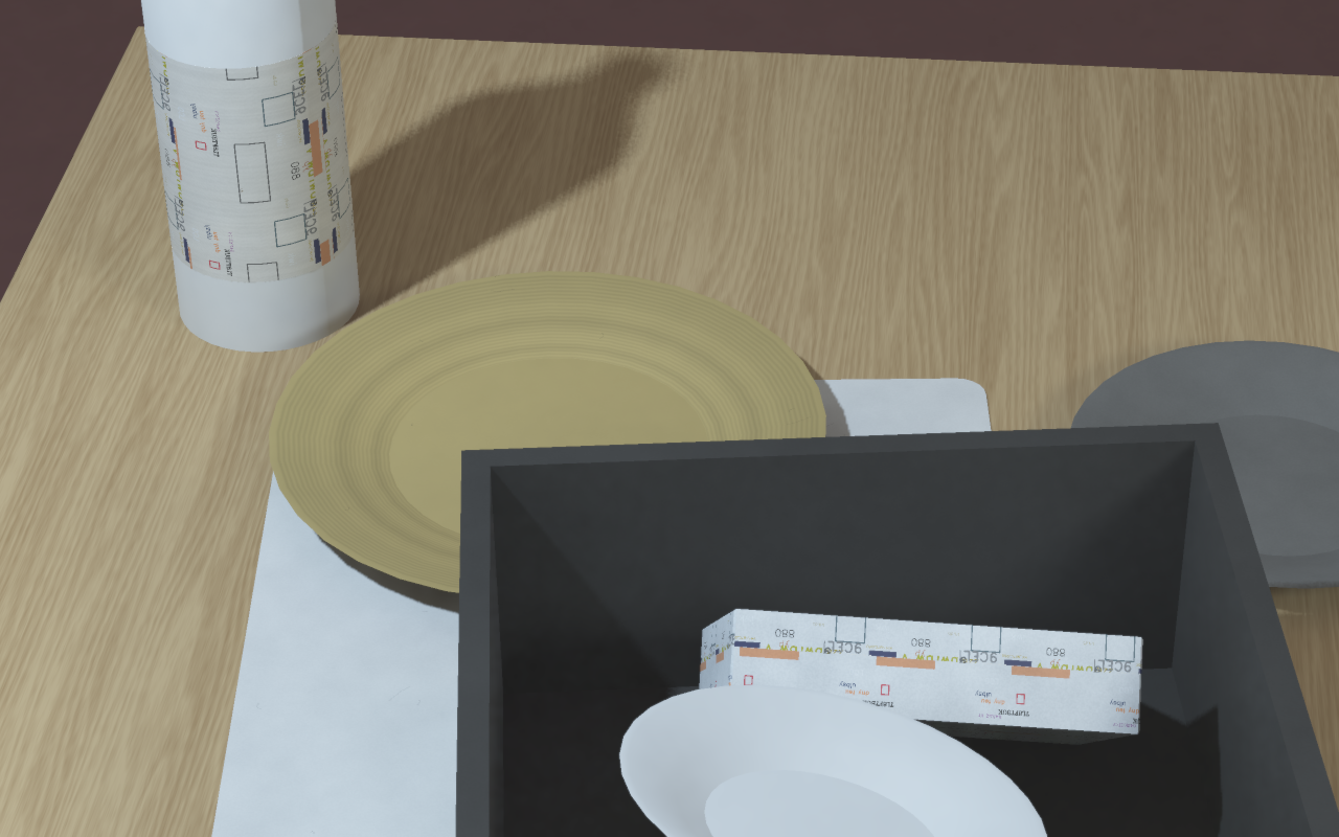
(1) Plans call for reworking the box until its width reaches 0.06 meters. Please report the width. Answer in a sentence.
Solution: Edge to edge, the box spans 0.04 meters.
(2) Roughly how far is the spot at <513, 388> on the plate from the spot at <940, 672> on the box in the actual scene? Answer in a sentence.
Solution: Measured point to point, the spot at <513, 388> on the plate and the spot at <940, 672> on the box are 0.36 meters apart.
